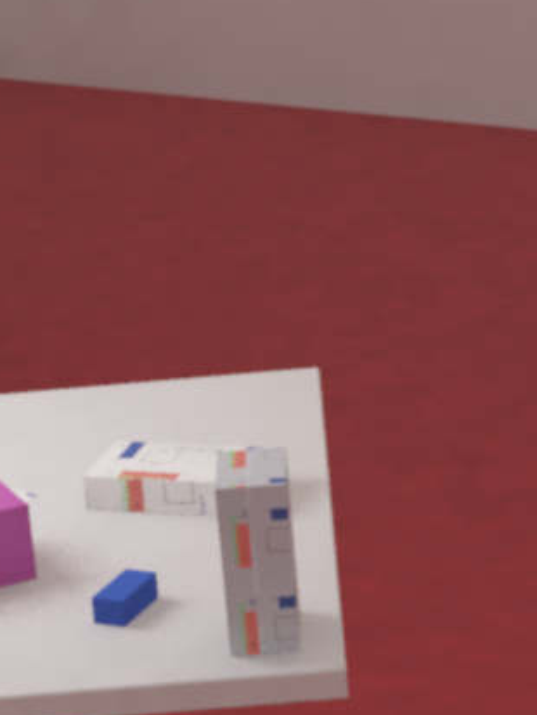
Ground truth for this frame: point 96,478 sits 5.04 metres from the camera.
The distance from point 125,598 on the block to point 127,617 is 0.02 metres.
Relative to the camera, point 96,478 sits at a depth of 5.04 metres.
